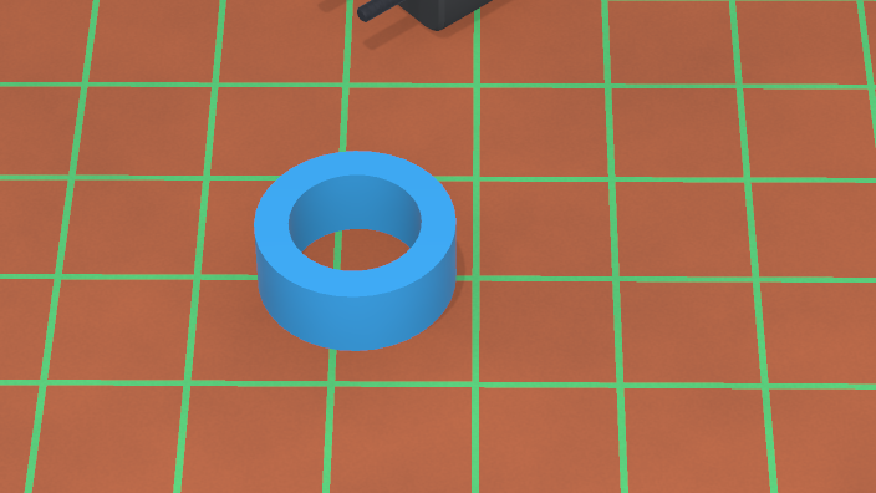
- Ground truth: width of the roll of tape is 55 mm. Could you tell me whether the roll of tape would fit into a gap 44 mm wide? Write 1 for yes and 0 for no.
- 0
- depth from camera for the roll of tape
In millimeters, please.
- That's 844 mm.
